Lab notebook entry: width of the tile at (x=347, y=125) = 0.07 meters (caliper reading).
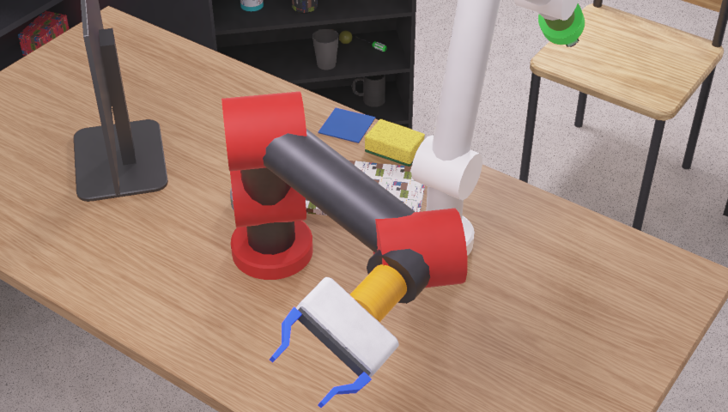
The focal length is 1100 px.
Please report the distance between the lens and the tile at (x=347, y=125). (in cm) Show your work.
Physical size ≈ 7.0 cm (as stated)
Edge pixels: (326, 120), (367, 130)
Size in the image = sqrt((367 - 326)^2 + (130 - 120)^2) = 42 px
Distance = focal length * physical size / size in the image = 1100 * 7.0 / 42 = 183.3 cm
